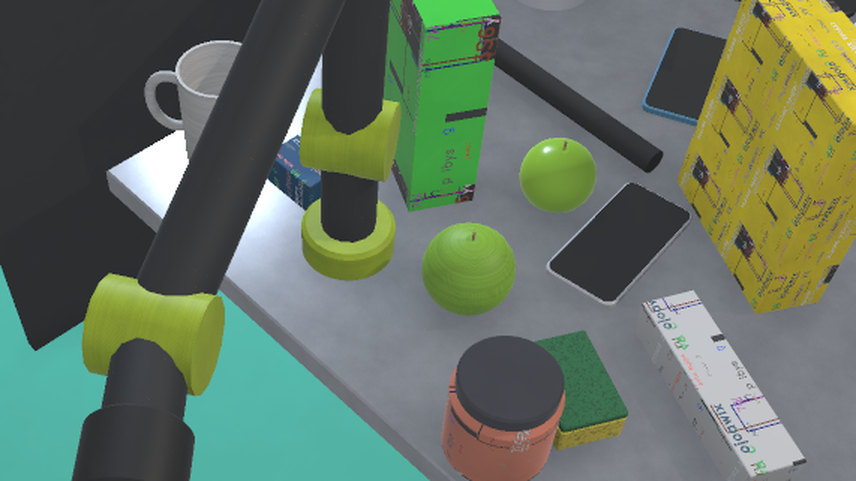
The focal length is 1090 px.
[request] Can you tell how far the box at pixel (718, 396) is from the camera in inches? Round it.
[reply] 34
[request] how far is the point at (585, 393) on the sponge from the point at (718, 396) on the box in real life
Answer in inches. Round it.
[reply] 4
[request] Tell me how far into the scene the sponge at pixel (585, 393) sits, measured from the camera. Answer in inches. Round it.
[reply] 34
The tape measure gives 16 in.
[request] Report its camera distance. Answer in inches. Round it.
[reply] 16
